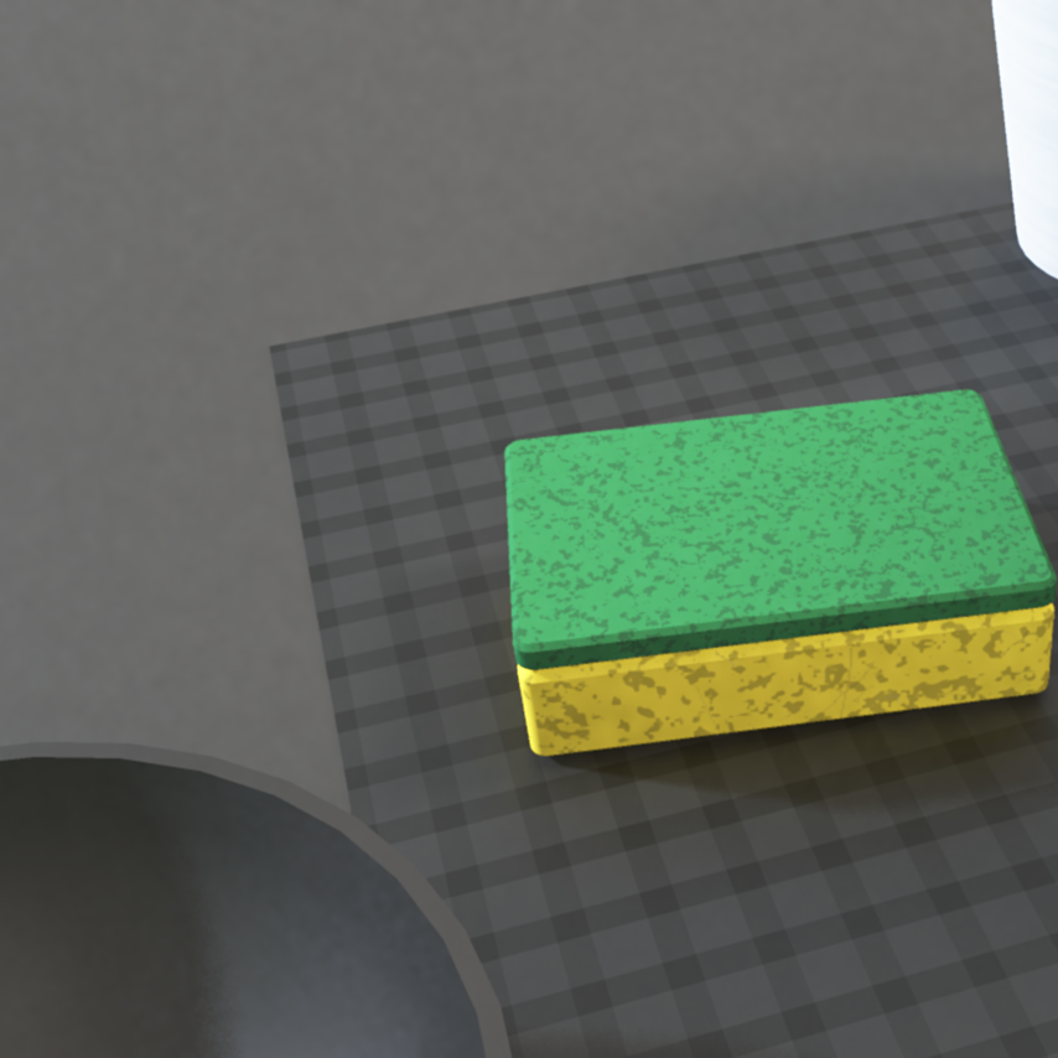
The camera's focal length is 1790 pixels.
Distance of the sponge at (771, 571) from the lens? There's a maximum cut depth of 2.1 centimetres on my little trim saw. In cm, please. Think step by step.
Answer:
Physical size ≈ 9.2 cm
Edge pixels: (511, 600), (1039, 534)
Size in pixels = √((1039 - 511)² + (600 - 534)²) = 532 px
Depth = focal length × physical size / size in pixels = 1790 × 9.2 / 532 = 31.0 cm
